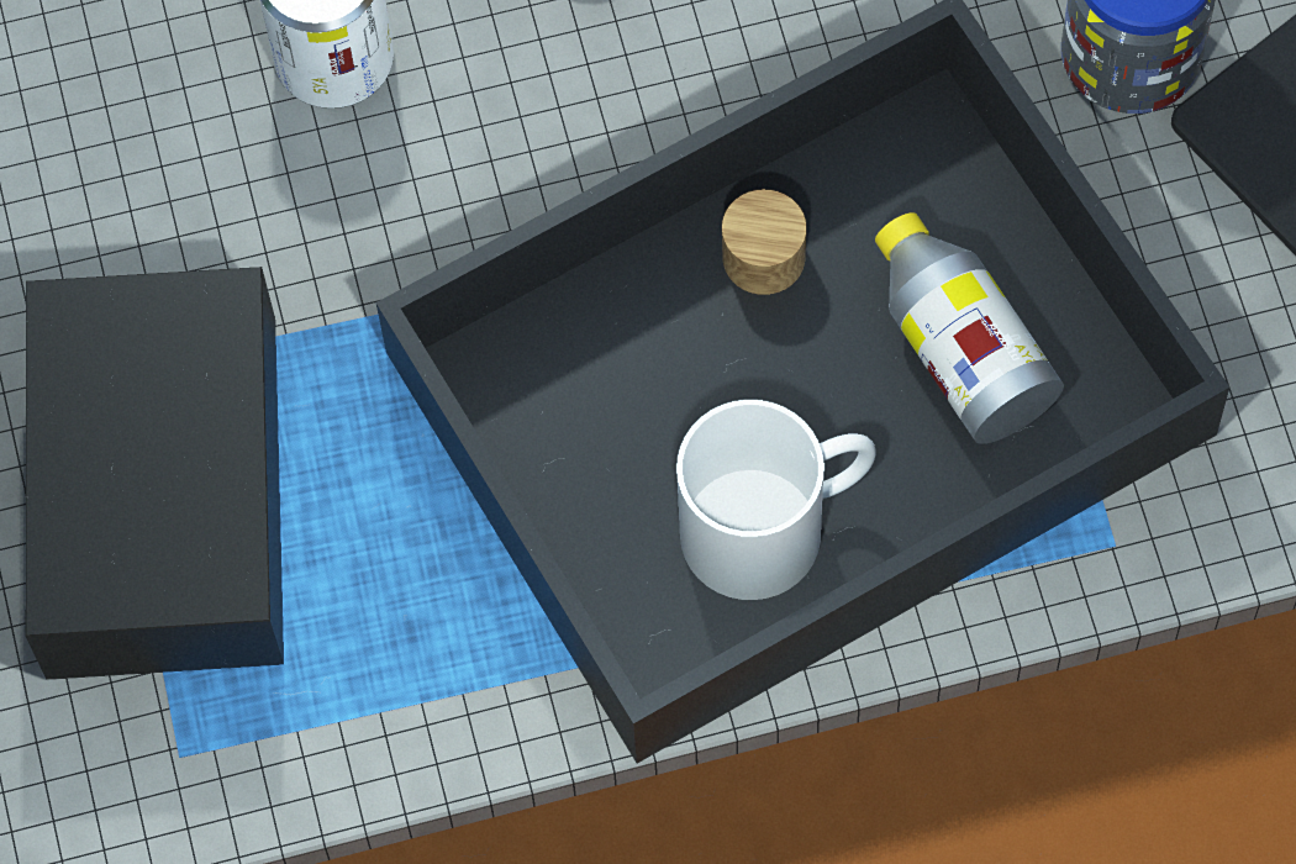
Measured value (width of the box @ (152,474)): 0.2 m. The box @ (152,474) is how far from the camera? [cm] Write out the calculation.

Real size = 20.0 cm (from the question)
Endpoints: (26, 476), (277, 470)
Apparent size = √((277 − 26)² + (476 − 470)²) = 251 px
Focal length ≈ 4210 px
Distance = focal length × real size / apparent size = 4210 × 20.0 / 251 = 335.5 cm
